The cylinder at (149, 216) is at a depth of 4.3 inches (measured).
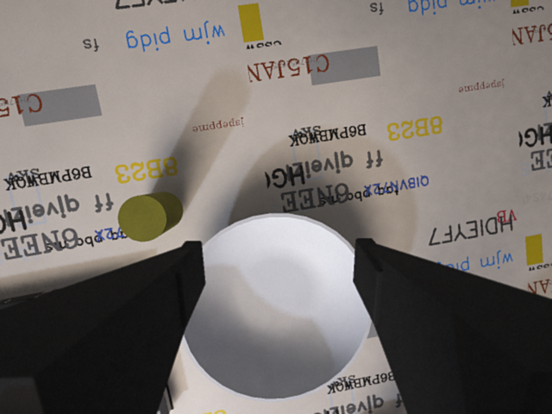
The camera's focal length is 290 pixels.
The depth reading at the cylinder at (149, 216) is 4.3 inches.
